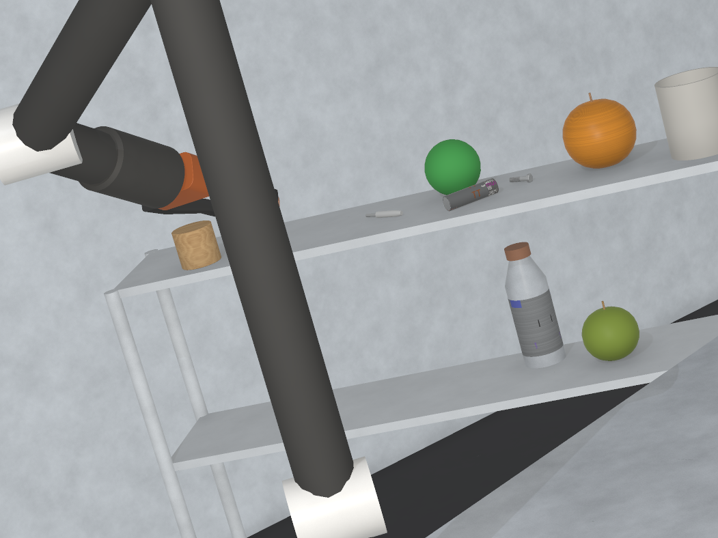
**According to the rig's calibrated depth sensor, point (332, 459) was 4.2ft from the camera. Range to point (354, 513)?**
4.2ft.

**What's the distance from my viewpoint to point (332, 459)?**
4.2ft.

